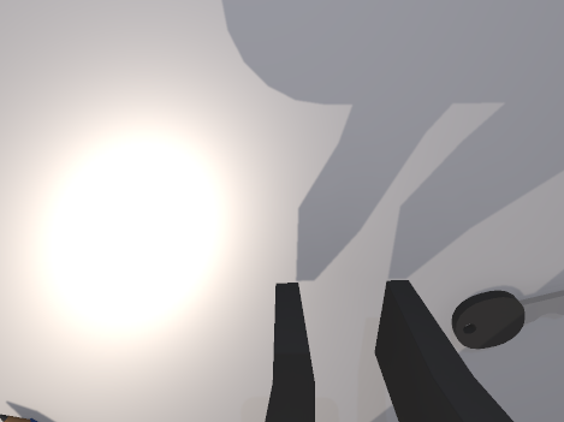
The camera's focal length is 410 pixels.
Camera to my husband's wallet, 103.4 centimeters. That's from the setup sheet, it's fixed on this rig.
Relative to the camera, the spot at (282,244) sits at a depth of 10.9 centimeters.
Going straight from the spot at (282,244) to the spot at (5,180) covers 7 centimeters.
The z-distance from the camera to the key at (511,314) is 12.2 centimeters.
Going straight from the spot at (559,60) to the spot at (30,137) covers 11.8 centimeters.
